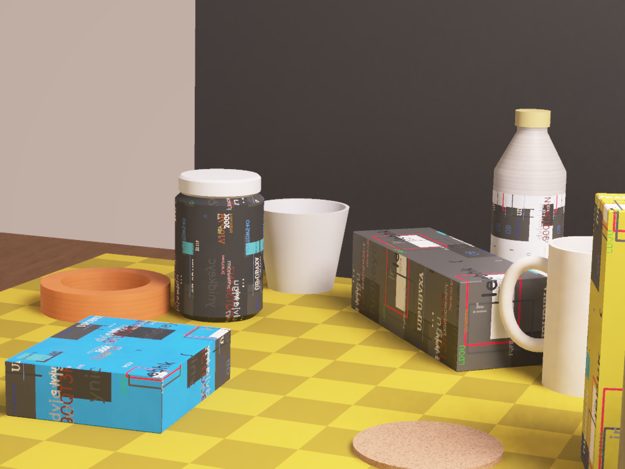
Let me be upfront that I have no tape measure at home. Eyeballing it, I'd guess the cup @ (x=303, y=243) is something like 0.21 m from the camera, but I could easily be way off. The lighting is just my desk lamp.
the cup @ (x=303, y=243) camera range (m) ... 1.292
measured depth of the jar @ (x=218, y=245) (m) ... 1.183
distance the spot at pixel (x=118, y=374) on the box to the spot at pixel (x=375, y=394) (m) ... 0.192
